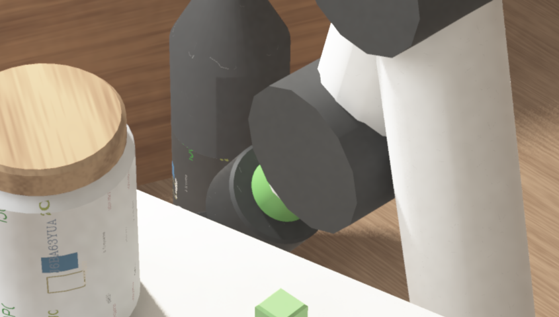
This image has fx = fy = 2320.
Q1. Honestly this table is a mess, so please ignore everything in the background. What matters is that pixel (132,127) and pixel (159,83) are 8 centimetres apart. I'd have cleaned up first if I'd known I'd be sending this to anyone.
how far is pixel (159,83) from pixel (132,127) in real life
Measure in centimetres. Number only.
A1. 8

